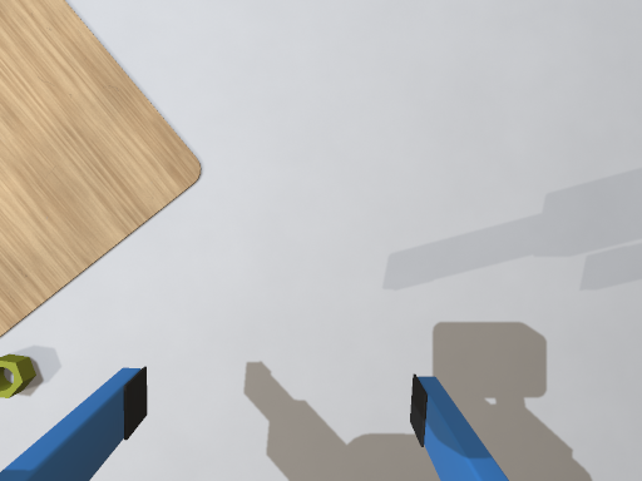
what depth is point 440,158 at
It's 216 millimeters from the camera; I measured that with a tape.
216 millimeters.
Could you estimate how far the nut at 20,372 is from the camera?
187 millimeters.
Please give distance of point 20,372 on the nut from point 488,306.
270 millimeters.
